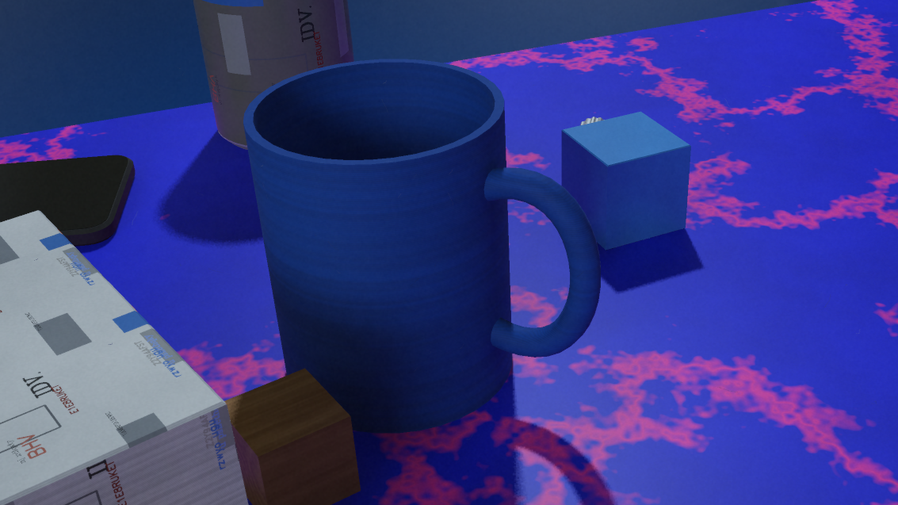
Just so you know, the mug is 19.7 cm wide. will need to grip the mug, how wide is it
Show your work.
Physical size ≈ 19.7 cm (given)
So the width is 19.7 cm.
